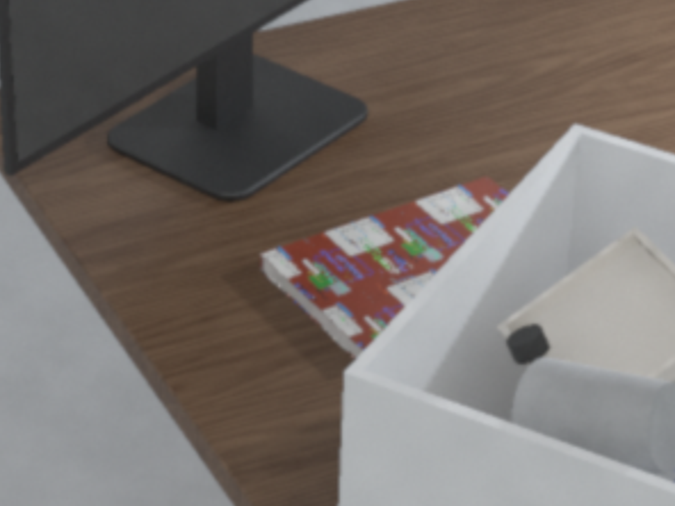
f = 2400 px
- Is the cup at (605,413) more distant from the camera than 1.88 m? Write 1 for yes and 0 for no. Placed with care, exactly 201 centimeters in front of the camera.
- 1
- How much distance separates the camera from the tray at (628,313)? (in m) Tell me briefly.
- 2.23 m from the camera.
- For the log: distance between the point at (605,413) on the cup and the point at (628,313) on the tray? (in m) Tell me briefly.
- 0.24 m
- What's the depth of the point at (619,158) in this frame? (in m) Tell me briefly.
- It's 2.39 m away.
